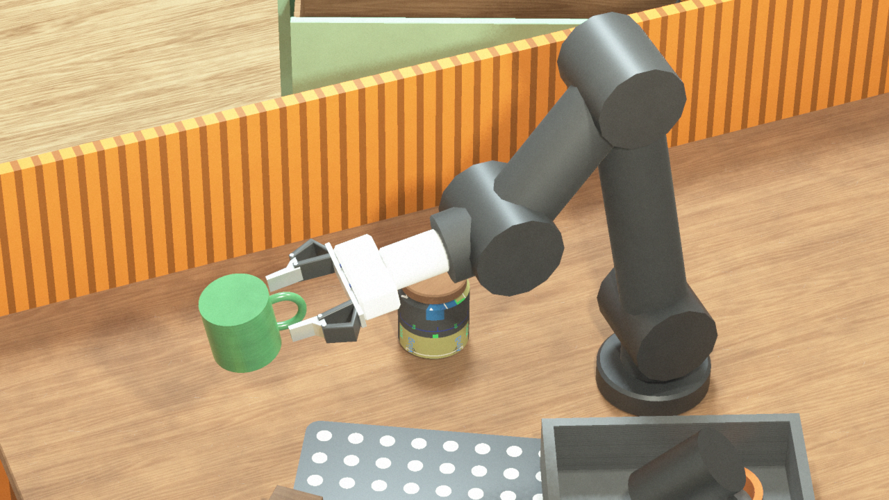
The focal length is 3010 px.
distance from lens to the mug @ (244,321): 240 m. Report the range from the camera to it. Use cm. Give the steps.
240 m can't be right, so I'll go by the picture.
Actual size ≈ 10.5 cm
Edge pixels: (204, 290), (280, 346)
Apparent size = √((280 − 204)² + (346 − 290)²) = 94 px
Distance = focal length × actual size ÷ apparent size = 3010 × 10.5 ÷ 94 = 336.2 cm
